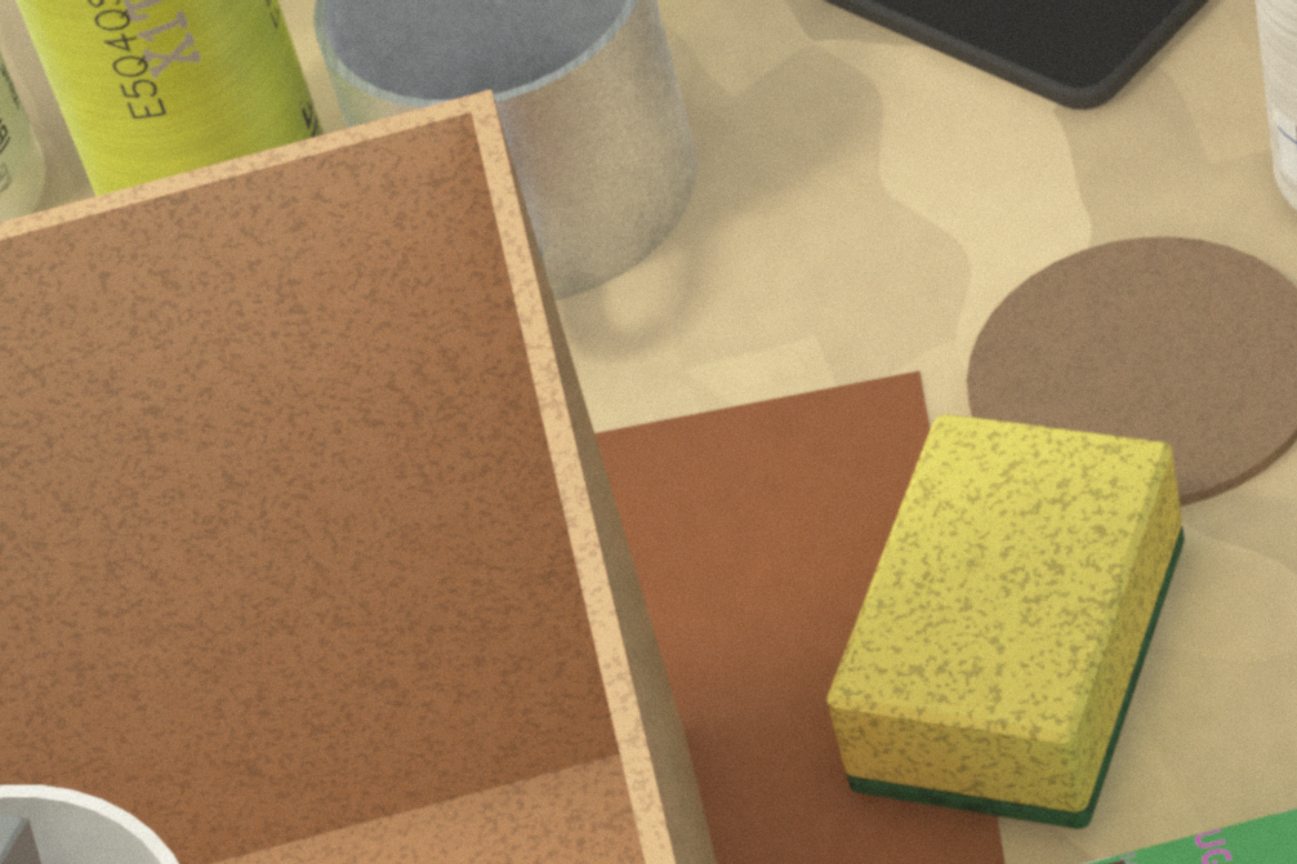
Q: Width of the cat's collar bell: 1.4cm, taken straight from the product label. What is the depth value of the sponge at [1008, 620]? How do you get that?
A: True span ~ 6.9 cm
Edge pixels: (875, 572), (1144, 662)
Apparent span = sqrt((1144 - 875)**2 + (662 - 572)**2) = 284 px
Focal length ~ 4160 px
Distance = focal length * true span / apparent span = 4160 * 6.9 / 284 = 101.1 cm
